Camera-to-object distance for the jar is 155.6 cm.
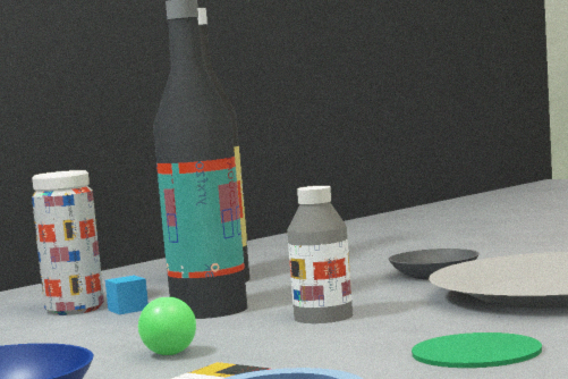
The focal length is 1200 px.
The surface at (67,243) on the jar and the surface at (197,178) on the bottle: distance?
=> 21.6 cm.
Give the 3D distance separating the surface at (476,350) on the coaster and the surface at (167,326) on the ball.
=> 32.1 cm.
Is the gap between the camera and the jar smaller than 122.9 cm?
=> No.
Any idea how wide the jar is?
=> 7.6 cm.
